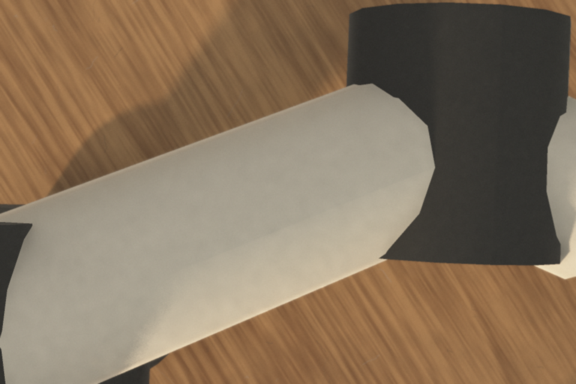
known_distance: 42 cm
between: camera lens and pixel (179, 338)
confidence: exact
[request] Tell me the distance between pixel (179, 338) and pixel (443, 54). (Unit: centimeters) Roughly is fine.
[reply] 13 cm
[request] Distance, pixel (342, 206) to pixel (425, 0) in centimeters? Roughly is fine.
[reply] 33 cm
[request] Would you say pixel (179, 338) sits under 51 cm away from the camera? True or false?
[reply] True.
